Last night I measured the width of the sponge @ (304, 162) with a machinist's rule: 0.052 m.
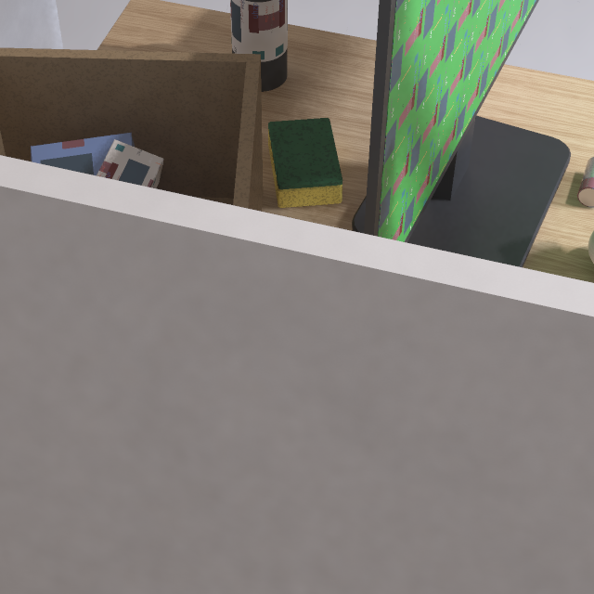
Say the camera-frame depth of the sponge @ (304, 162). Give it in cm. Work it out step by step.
True size = 5.2 cm (as stated)
Opposite edges: (271, 165), (338, 160)
Apparent size = √((338 - 271)² + (165 - 160)²) = 67 px
Focal length ≈ 1260 px
Depth = focal length × true size / apparent size = 1260 × 5.2 / 67 = 97.8 cm
